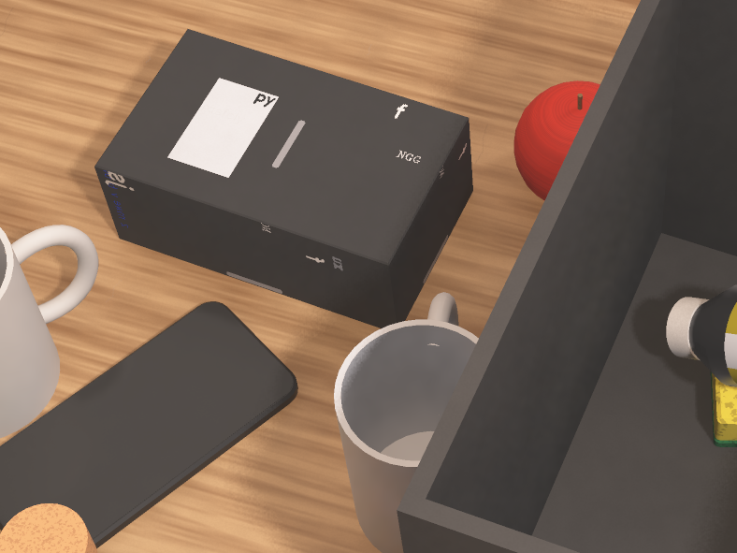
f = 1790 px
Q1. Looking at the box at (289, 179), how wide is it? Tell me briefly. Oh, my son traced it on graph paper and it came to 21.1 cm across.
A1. 21.1 cm

